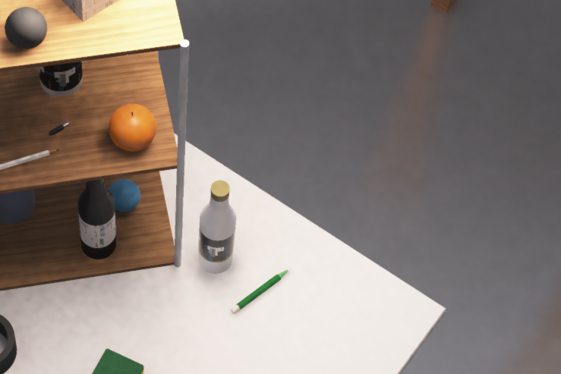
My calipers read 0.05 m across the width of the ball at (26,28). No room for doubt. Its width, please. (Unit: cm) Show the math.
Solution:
Physical size ≈ 5.0 cm (as stated)
No estimate is needed, so the answer is 5.0 cm.
